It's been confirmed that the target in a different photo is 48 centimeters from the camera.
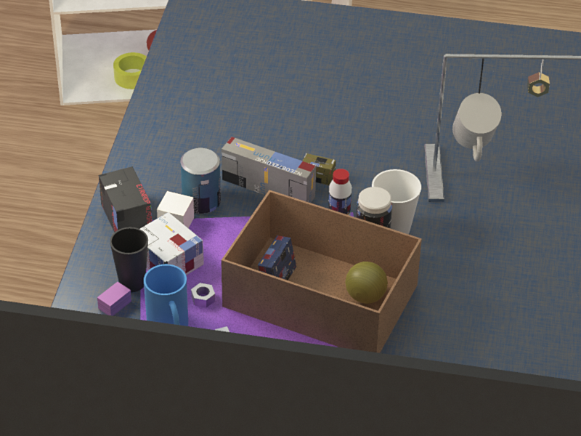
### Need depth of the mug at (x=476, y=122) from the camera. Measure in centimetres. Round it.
307

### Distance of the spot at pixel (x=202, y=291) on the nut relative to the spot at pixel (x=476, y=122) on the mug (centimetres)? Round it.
60

